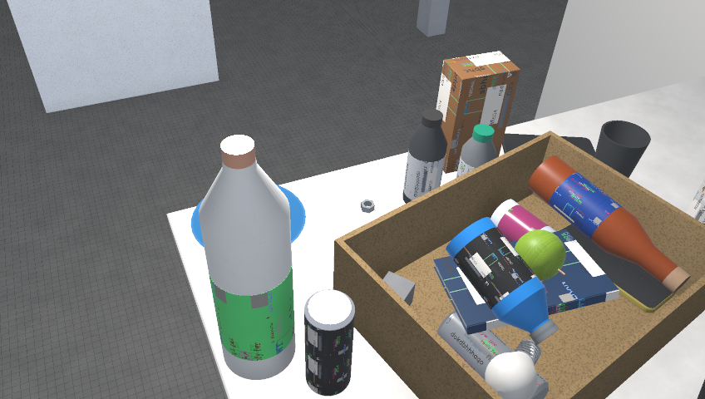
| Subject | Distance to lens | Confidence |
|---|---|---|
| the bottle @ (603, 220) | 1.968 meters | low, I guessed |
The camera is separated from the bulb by 0.621 meters.
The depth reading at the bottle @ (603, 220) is 0.792 meters.
